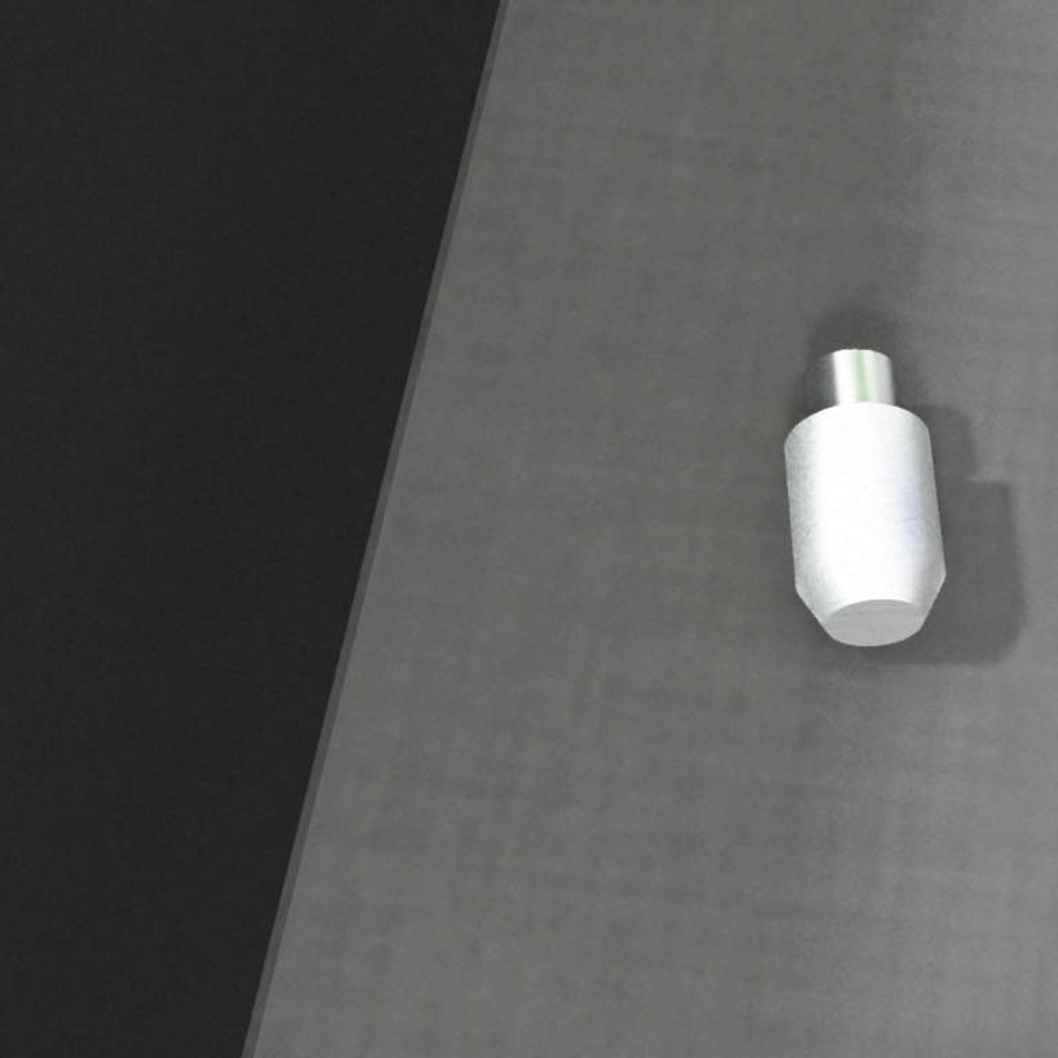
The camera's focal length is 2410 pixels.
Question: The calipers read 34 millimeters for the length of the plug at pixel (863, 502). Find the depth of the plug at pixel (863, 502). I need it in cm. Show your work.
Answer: Actual span = 3.4 cm (your figure)
Opposite edges: (851, 346), (876, 645)
Apparent span = √((876 − 851)² + (645 − 346)²) = 300 px
Depth = focal length × actual span / apparent span = 2410 × 3.4 / 300 = 27.3 cm
